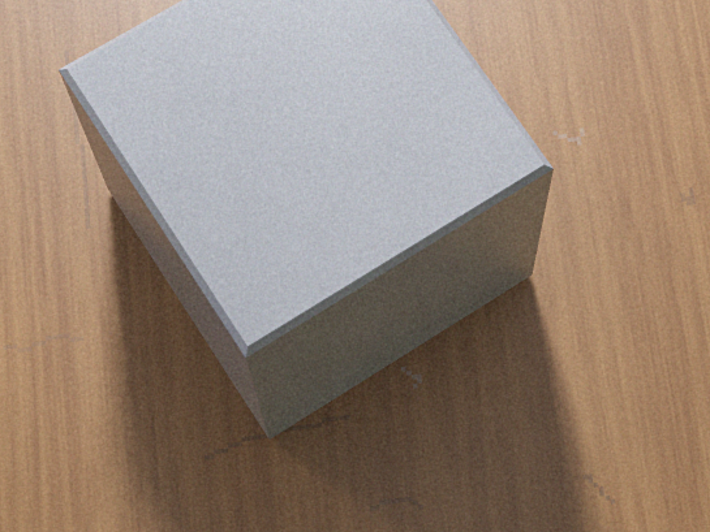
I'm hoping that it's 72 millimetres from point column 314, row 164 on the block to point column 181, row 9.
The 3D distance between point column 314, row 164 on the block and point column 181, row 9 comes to 30 millimetres.
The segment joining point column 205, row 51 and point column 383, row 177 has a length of 32 millimetres.
